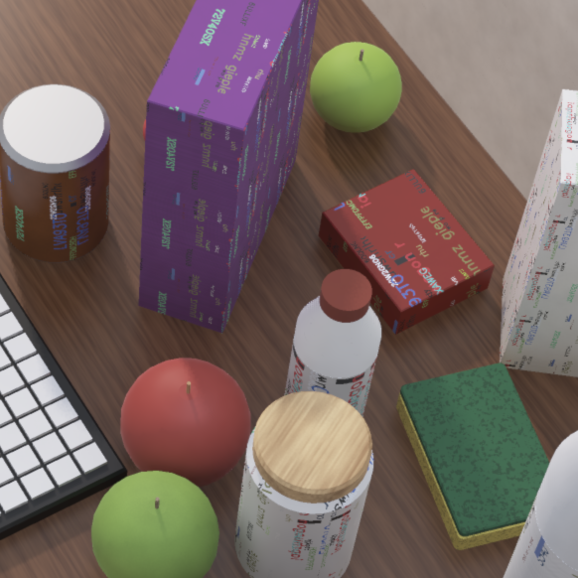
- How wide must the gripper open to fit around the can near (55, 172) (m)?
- That'd be about 0.071 m.
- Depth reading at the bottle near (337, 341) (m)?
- Somewhere near 1.161 m.
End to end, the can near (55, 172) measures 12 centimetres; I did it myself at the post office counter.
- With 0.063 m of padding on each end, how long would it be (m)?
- That would be 0.246 m.
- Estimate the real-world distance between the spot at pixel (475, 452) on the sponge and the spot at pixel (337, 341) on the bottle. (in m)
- It comes to 0.127 m.
